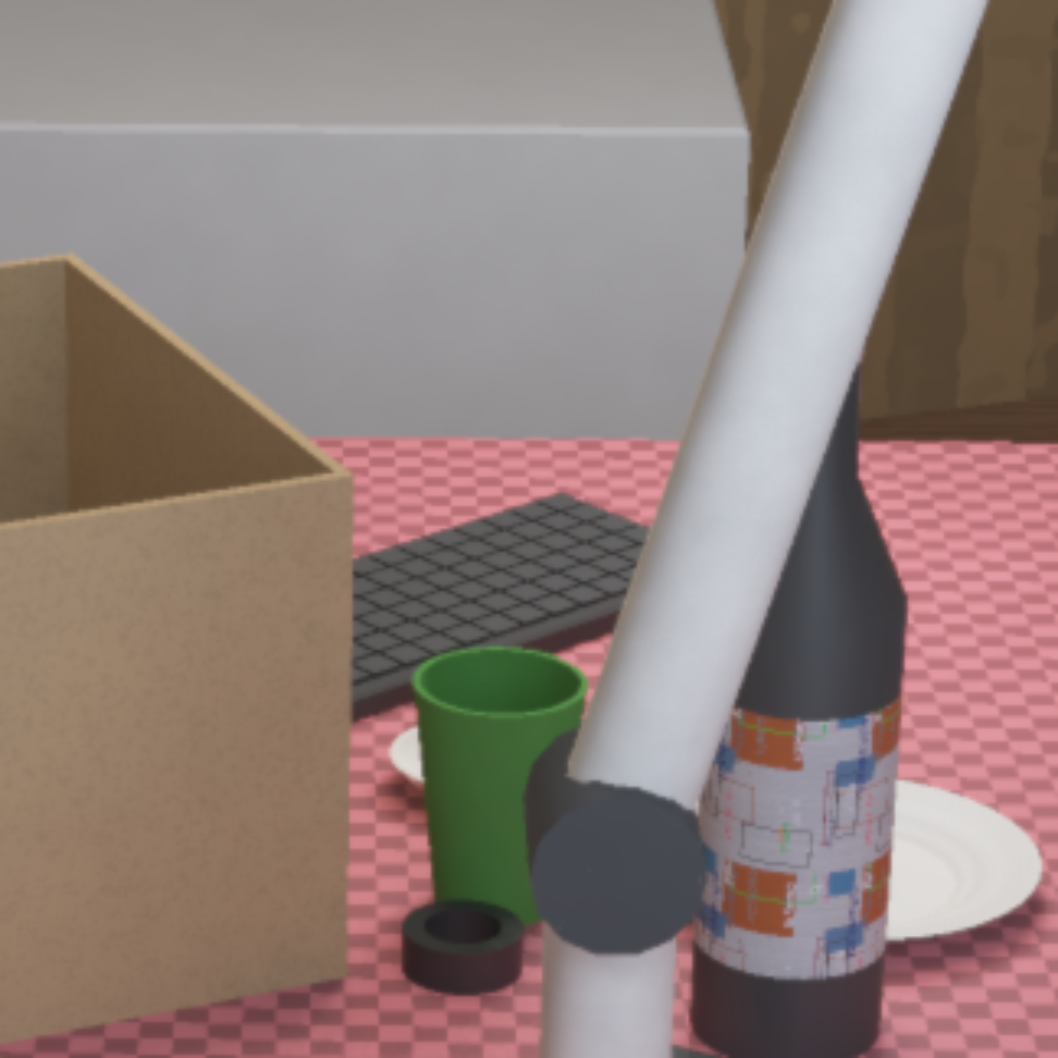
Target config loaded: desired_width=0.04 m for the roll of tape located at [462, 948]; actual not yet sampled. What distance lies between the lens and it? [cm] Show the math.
Real size: about 4.8 cm
Edges: (403, 948), (520, 948)
Size in the image = 520 - 403 = 117 px
Focal length: about 4750 px
Distance = focal length * real size / size in the image = 4750 * 4.8 / 117 = 194.9 cm
